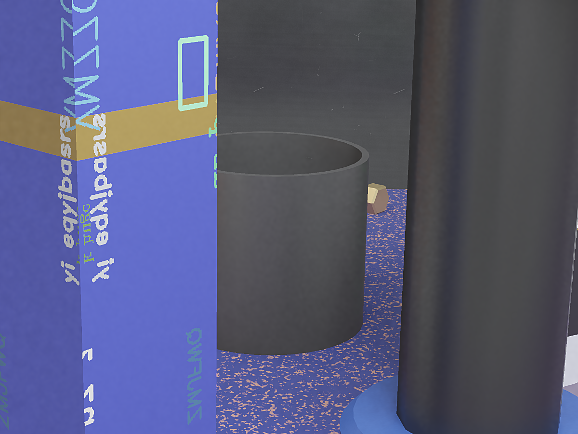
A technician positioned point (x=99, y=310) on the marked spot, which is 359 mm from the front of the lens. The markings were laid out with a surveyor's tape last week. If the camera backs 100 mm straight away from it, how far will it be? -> 459 mm
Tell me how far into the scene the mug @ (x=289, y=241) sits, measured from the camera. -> 672 mm
